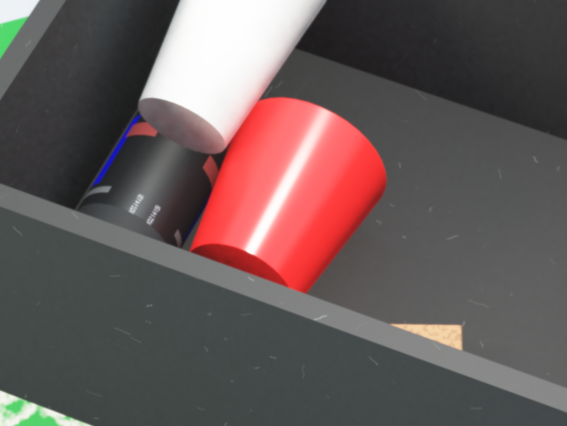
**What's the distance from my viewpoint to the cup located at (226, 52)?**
1.53 metres

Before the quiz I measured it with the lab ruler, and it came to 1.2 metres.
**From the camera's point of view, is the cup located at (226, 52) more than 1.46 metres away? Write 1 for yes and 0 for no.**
0

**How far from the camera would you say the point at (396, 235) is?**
1.26 metres

